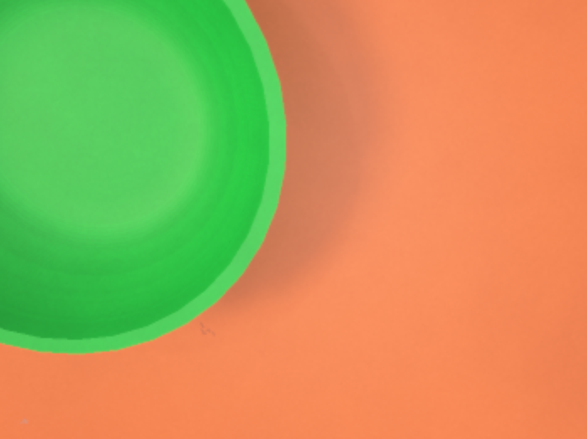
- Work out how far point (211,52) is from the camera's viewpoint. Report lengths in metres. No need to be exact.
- The camera is separated from point (211,52) by 0.14 m.
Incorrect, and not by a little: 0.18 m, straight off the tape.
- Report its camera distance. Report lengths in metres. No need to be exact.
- The range from the camera to point (211,52) is 0.18 m.
